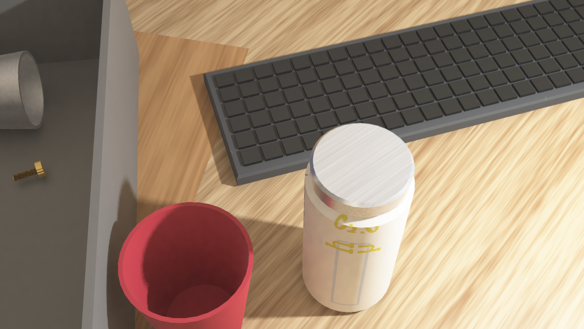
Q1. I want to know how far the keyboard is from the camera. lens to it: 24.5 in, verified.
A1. 24.5 in

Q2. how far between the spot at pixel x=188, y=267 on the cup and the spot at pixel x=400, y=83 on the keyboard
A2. 10.6 in

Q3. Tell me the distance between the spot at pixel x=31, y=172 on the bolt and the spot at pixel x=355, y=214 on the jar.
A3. 12.5 in

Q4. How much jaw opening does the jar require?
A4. 2.6 in

